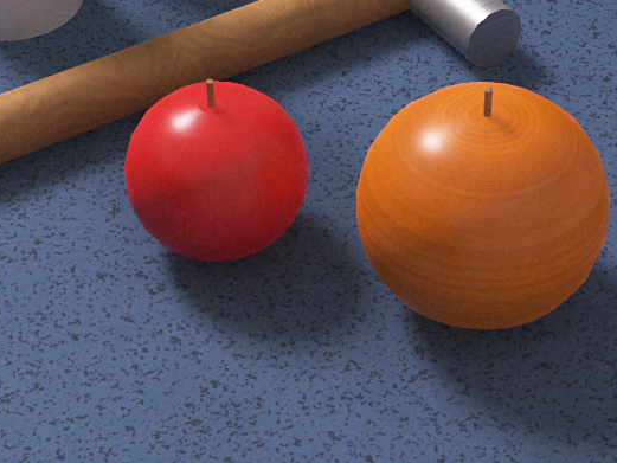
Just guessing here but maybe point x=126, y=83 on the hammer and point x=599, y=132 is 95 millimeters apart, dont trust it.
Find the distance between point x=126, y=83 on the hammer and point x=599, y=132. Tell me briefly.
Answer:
approx 184 millimeters
